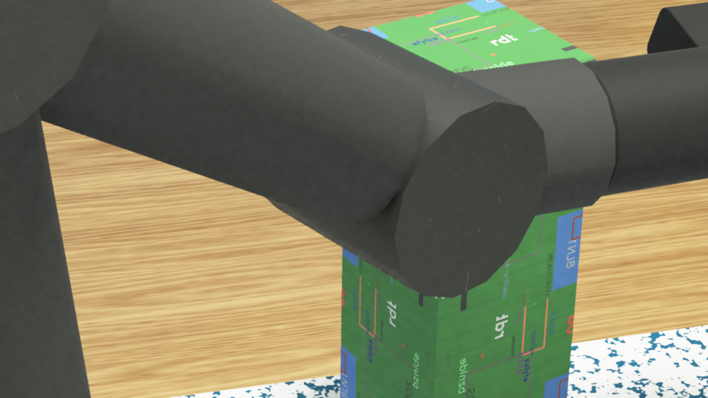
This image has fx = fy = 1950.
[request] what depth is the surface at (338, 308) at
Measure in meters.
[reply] 2.584 m.
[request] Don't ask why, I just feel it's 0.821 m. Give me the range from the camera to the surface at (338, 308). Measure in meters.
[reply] 2.584 m.
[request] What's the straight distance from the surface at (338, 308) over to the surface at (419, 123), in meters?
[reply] 1.989 m.
